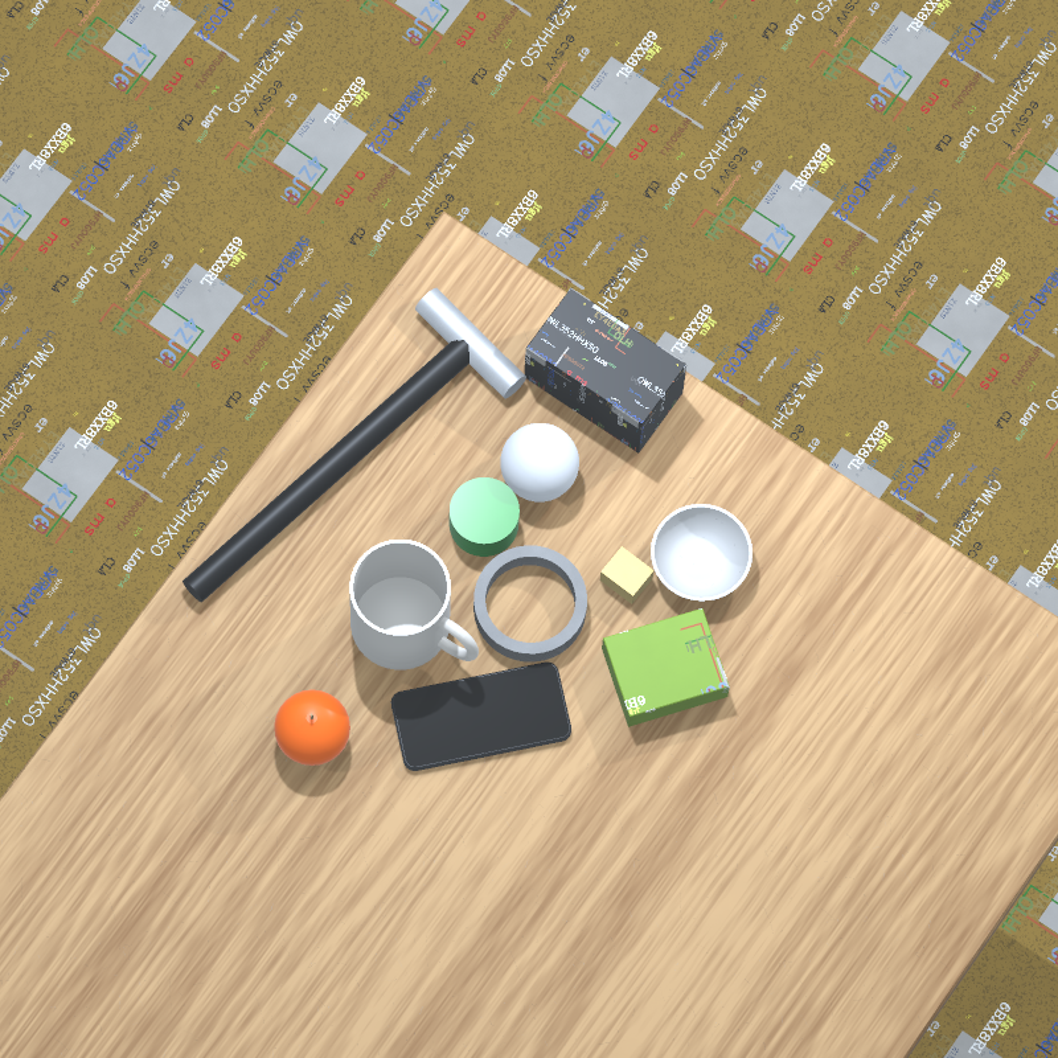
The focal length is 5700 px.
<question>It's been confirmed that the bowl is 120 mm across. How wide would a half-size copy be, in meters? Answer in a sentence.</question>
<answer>That would be 0.06 meters.</answer>
